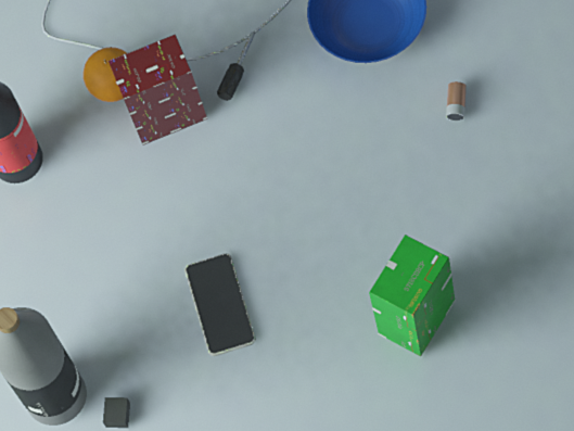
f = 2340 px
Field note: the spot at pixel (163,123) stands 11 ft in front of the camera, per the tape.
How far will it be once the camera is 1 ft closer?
10 ft
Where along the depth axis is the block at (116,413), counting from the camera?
10.5 ft
